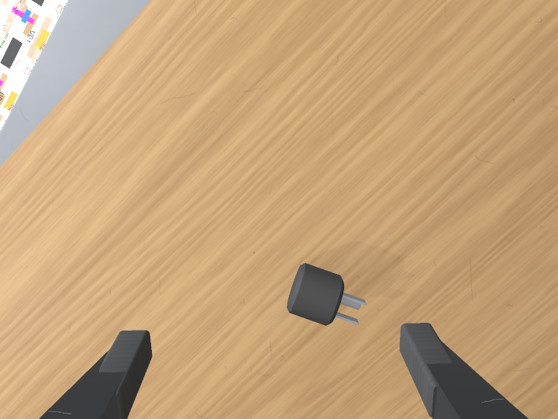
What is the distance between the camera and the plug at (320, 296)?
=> 27.4cm
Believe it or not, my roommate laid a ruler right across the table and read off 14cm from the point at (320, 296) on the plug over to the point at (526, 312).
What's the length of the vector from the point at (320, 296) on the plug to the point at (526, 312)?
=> 14cm
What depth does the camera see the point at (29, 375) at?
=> 33.7cm
